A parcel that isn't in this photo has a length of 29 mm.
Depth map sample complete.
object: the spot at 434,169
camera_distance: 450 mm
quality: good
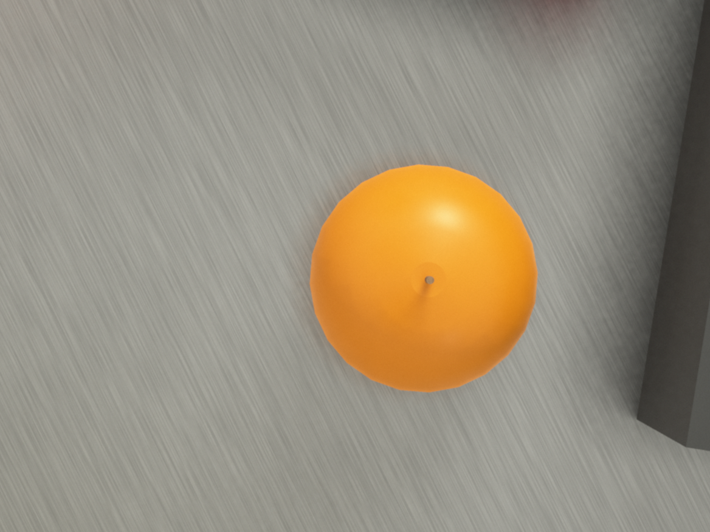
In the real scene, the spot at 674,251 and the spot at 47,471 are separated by 248 mm, point to point.
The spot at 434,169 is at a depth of 450 mm.
